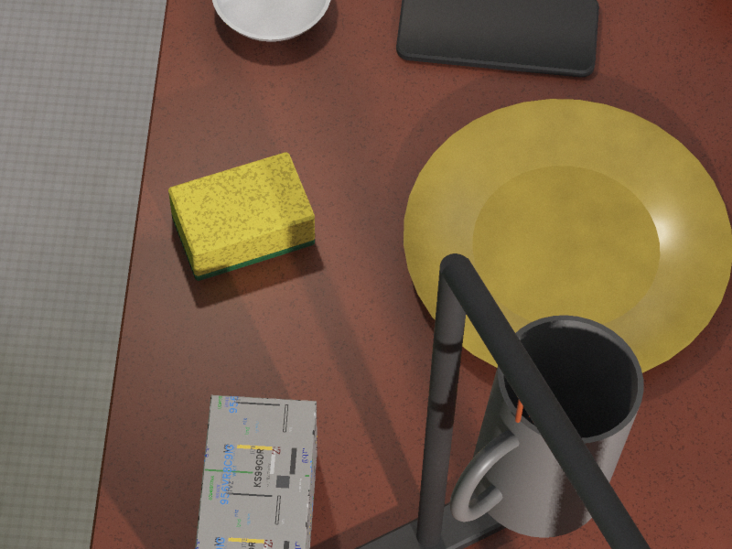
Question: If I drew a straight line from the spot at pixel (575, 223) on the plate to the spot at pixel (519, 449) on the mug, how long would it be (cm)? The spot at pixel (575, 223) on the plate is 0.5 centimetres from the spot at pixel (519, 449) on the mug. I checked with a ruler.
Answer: About 43 centimetres, going by the photo. Is 0.5 centimetres a typo?

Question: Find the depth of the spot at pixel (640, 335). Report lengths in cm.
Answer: about 147.5 centimetres

